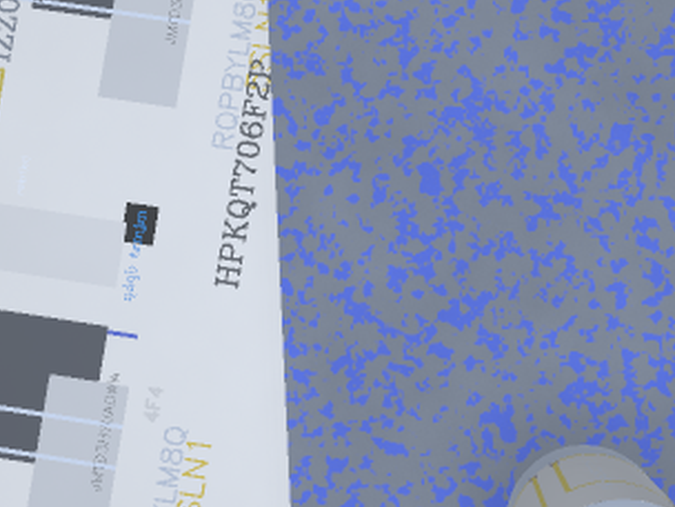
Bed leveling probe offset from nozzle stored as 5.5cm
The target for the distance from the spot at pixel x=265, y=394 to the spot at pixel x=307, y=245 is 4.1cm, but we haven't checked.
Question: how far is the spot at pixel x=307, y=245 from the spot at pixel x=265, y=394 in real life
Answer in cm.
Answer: 5.7cm

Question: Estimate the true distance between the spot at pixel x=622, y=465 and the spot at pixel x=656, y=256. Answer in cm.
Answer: 7.7cm

